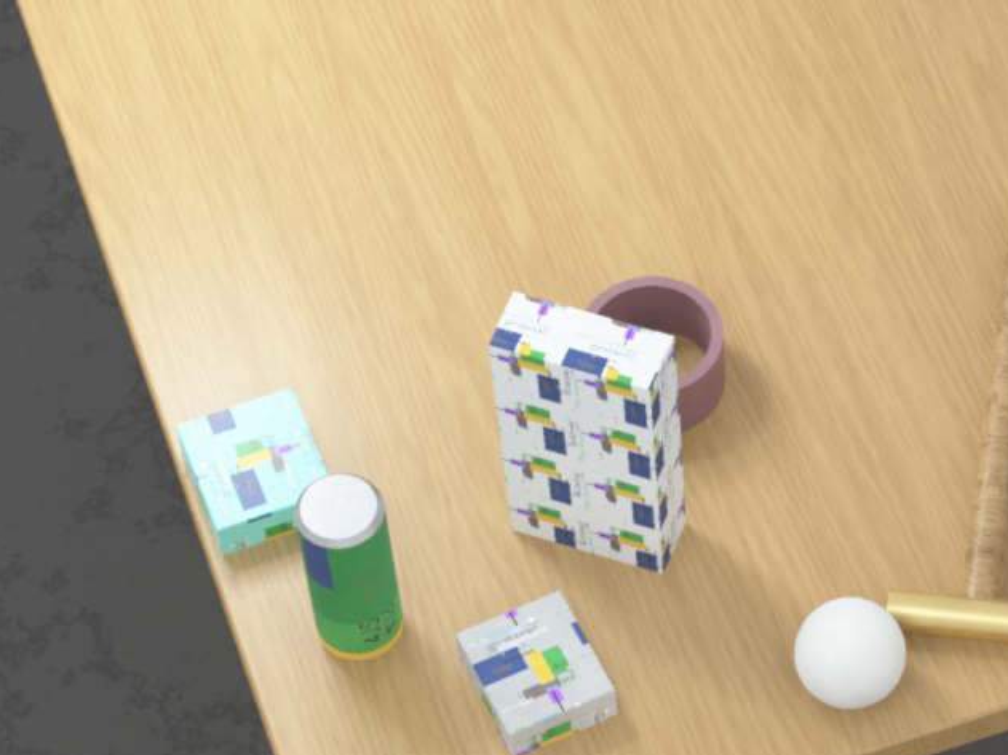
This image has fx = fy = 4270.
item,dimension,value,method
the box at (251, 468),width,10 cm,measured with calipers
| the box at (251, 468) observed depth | 344 cm |
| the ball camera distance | 329 cm |
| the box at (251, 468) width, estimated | 10 cm |
